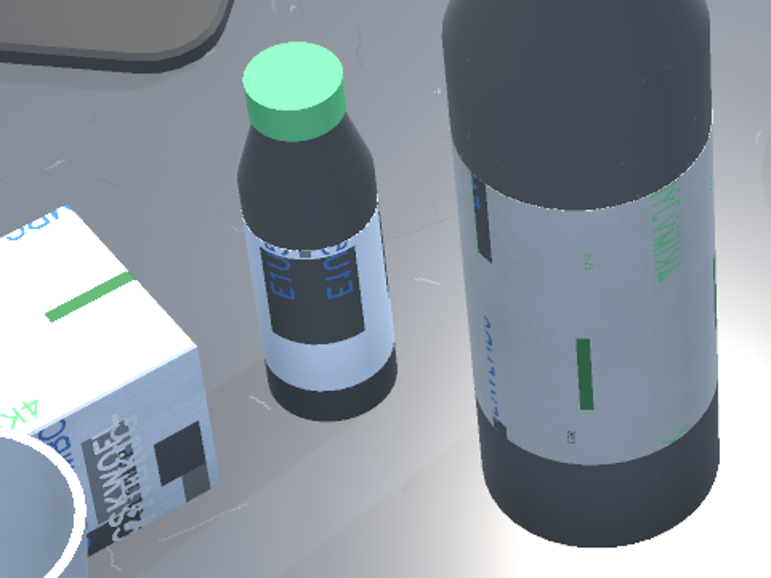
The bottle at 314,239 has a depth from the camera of 112.1 cm.
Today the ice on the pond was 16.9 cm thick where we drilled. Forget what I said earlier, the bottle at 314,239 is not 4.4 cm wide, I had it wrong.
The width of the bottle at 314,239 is 4.1 cm.
